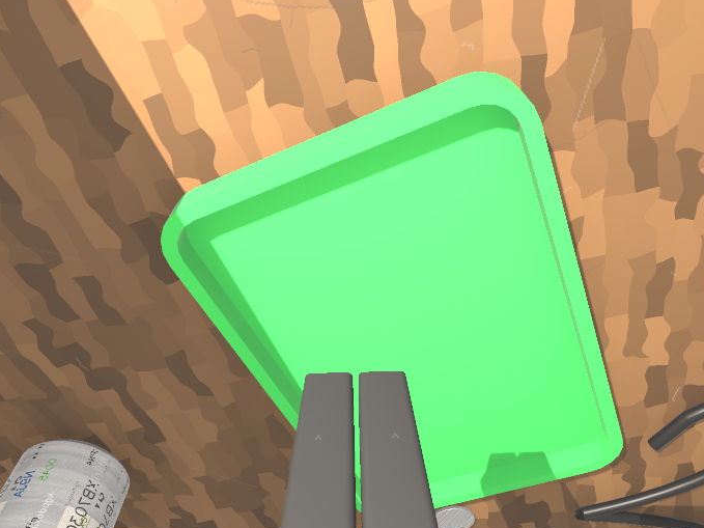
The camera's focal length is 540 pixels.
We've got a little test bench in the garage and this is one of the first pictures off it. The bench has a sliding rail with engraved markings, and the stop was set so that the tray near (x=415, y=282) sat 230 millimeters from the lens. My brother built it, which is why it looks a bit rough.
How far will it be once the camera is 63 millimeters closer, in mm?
167 millimeters
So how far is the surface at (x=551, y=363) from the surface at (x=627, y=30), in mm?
147 millimeters
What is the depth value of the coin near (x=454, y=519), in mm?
333 millimeters
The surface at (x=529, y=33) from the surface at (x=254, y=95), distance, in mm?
94 millimeters
